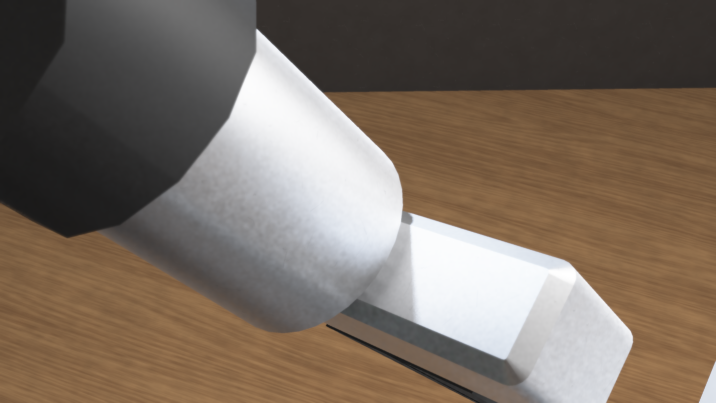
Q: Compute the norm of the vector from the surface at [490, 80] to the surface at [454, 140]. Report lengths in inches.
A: Approx. 12.1 inches
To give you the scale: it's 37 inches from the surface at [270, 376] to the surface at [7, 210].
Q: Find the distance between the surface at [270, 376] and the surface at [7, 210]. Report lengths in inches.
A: 37 inches
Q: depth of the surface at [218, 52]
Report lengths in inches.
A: Approx. 6.2 inches
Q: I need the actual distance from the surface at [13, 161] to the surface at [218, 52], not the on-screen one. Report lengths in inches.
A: Approx. 1.5 inches
